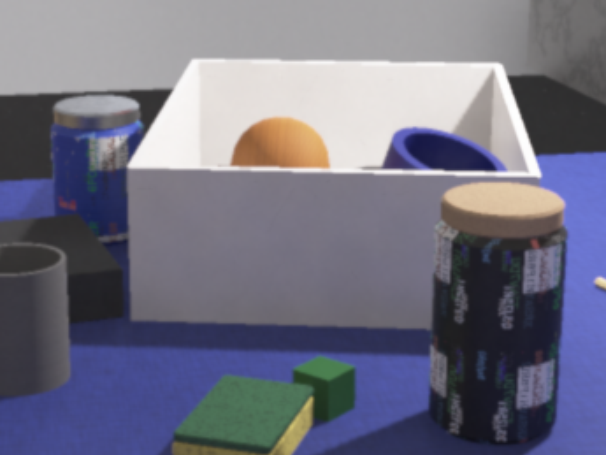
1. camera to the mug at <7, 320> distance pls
99.9 centimeters.
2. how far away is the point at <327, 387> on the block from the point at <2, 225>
38.9 centimeters.
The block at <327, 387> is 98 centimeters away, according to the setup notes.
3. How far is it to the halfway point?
49 centimeters.
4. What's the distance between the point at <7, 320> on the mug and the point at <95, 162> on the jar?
31.6 centimeters.
